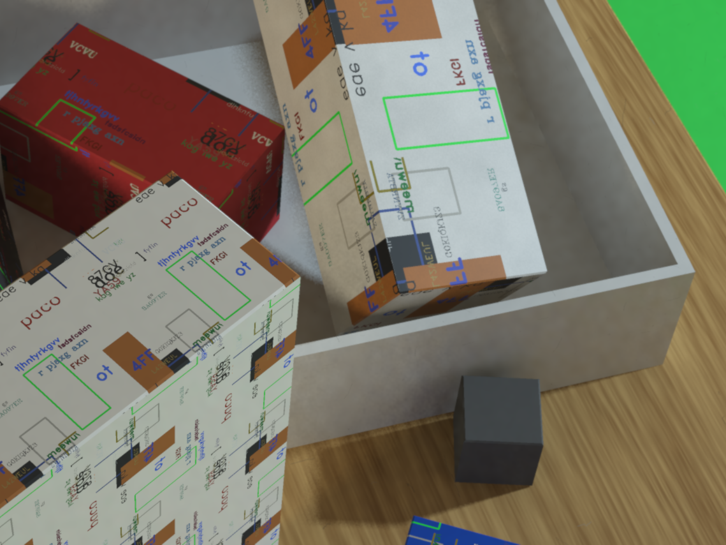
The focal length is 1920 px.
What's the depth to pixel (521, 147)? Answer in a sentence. The camera sees pixel (521, 147) at a depth of 1020 millimetres.
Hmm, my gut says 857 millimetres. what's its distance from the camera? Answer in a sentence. The range from the camera to pixel (521, 147) is 1020 millimetres.
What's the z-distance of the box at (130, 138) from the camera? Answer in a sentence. Along the camera's viewing axis, the box at (130, 138) is 908 millimetres out.
